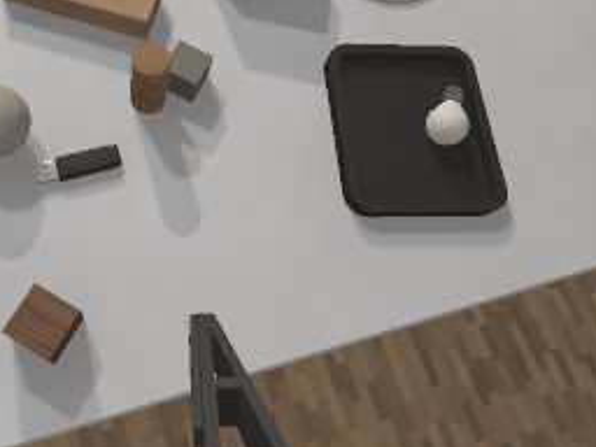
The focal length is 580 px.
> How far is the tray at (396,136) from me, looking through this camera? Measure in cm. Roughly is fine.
40 centimeters.
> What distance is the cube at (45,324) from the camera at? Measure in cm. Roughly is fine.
28 centimeters.
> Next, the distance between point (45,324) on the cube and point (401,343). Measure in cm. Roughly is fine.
93 centimeters.
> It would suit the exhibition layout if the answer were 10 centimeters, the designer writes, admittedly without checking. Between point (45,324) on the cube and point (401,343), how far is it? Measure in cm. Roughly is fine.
93 centimeters.
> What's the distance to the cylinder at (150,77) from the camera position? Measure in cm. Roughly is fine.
32 centimeters.
